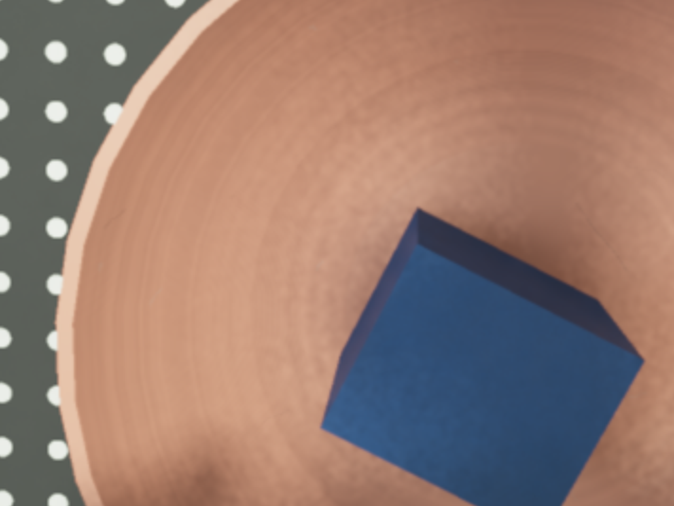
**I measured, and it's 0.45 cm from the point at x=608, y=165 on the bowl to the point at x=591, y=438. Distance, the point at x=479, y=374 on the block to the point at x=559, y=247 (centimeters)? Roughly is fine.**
5 cm

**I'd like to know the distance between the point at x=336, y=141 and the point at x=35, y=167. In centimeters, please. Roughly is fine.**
7 cm

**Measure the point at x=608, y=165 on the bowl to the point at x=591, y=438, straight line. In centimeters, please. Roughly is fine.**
About 6 cm, going by the photo. Is 0.45 cm a typo?

